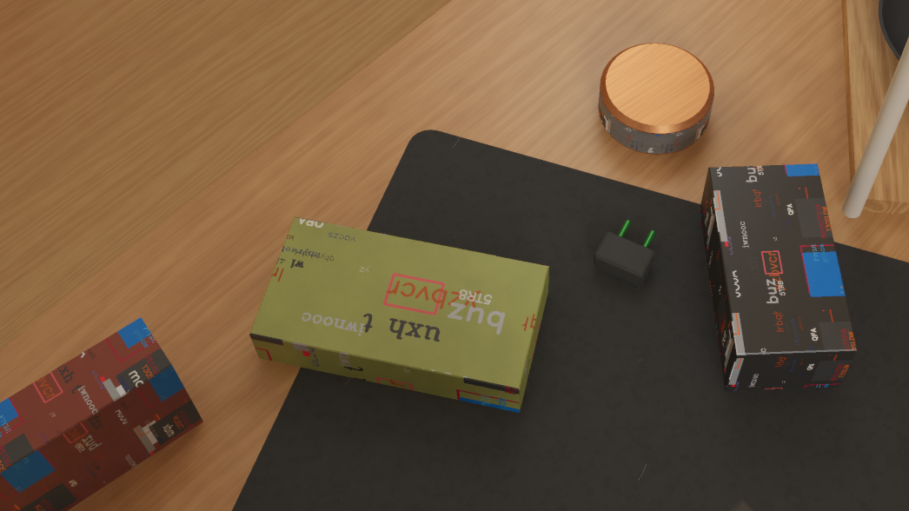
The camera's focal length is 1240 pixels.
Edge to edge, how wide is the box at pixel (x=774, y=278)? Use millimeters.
Close to 85 mm.

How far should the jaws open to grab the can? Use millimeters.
I'd put it at 83 mm.

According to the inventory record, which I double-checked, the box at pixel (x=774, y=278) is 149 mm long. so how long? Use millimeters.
That's given as 149 mm.

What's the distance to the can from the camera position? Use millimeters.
The camera is 910 mm from the can.

